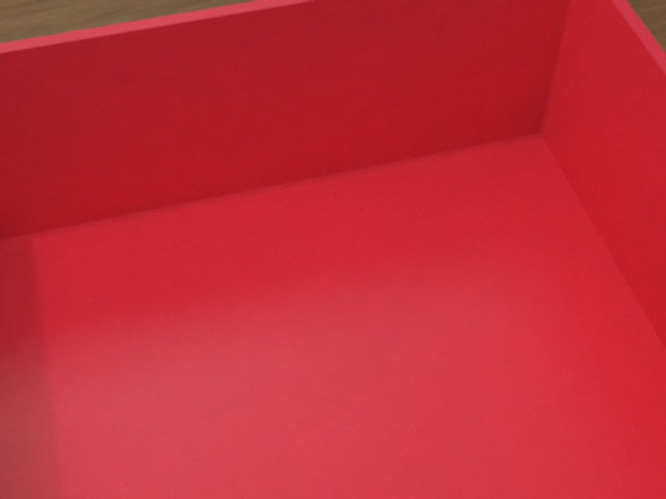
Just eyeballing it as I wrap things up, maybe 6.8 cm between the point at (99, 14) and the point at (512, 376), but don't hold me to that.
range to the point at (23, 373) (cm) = 32.5
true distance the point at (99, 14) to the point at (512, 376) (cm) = 155.2
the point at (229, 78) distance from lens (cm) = 33.4
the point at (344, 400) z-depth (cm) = 32
